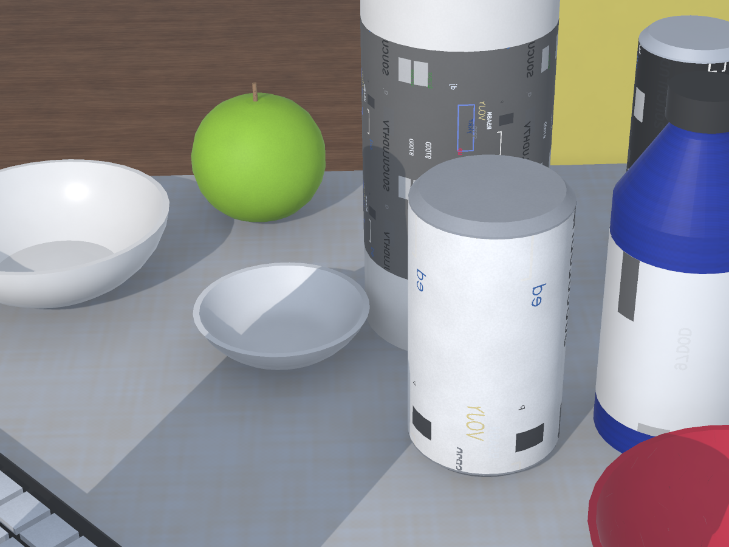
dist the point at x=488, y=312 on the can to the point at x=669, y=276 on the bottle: 7 centimetres
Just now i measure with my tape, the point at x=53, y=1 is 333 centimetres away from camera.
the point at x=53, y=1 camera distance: 333 centimetres
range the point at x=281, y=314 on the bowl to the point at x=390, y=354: 6 centimetres
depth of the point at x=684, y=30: 65 centimetres
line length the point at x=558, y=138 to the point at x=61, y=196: 180 centimetres
